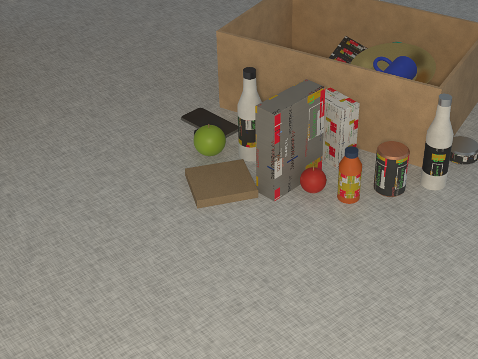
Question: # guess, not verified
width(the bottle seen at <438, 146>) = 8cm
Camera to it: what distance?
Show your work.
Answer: Real size ≈ 5.9 cm
Opposite edges: (425, 140), (451, 143)
Size in the image = √((451 - 425)² + (143 - 140)²) = 26 px
Focal length ≈ 790 px
Distance = focal length × real size / size in the image = 790 × 5.9 / 26 = 179.3 cm
